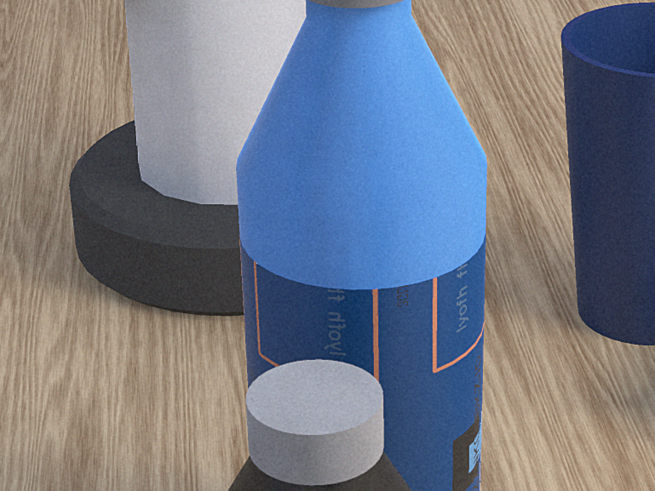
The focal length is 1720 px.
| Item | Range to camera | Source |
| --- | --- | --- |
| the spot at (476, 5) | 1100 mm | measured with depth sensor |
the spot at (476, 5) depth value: 1100 mm
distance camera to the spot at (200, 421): 690 mm
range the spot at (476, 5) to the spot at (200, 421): 489 mm
